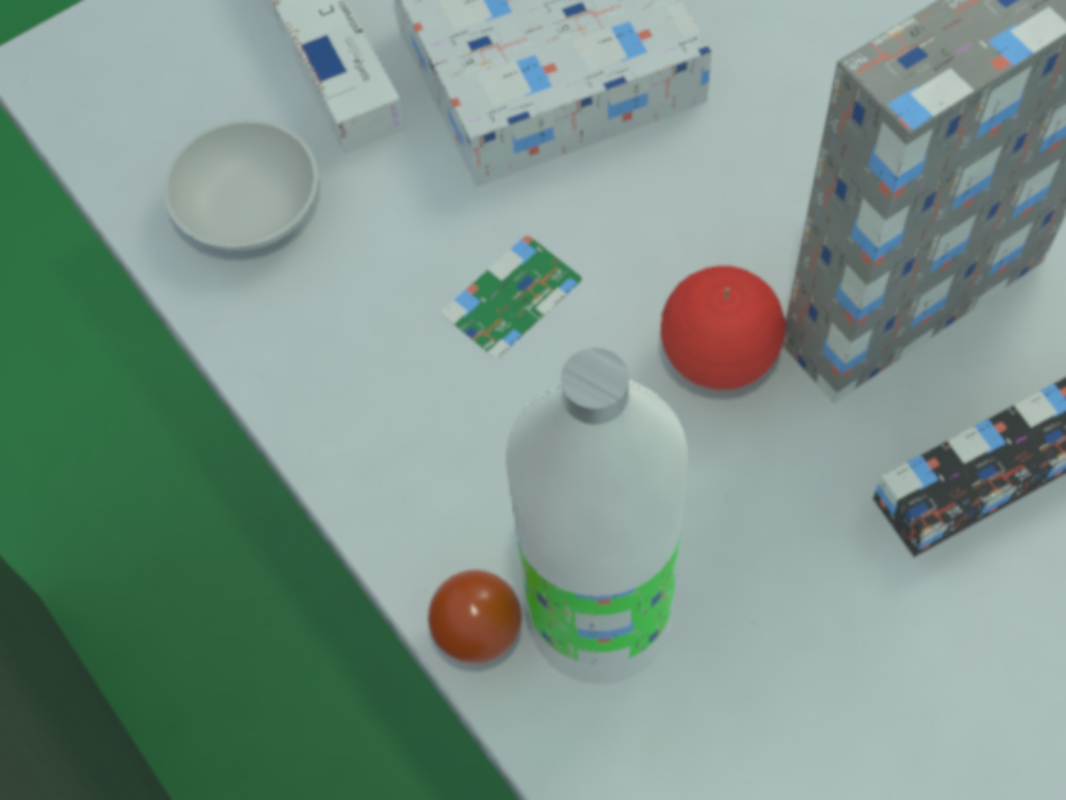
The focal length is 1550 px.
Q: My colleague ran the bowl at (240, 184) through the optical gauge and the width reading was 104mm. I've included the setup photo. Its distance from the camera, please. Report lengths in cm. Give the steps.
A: Real size = 10.4 cm (as stated)
Opposite edges: (165, 185), (316, 185)
Size in the image = 316 - 165 = 151 px
Distance = focal length * real size / size in the image = 1550 * 10.4 / 151 = 106.8 cm
